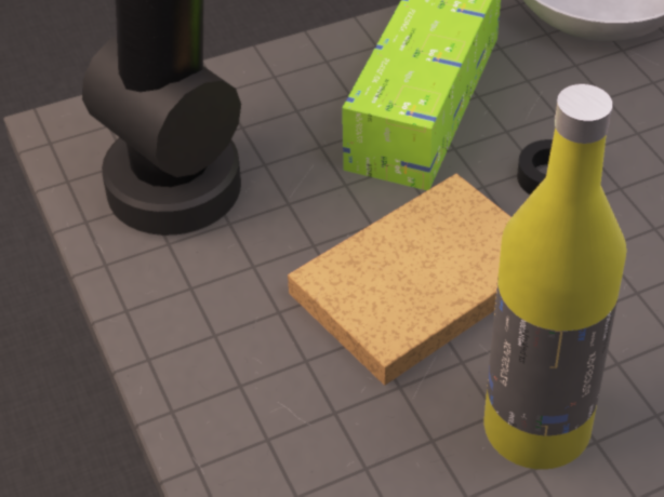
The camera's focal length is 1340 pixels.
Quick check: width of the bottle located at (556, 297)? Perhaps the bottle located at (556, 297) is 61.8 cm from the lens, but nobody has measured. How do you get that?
Depth ~ 80.8 cm
Opposite edges: (499, 270), (620, 282)
Apparent size = sqrt((620 - 499)**2 + (282 - 270)**2) = 122 px
Real size = depth * apparent size / focal length = 80.8 * 122 / 1340 = 7.4 cm
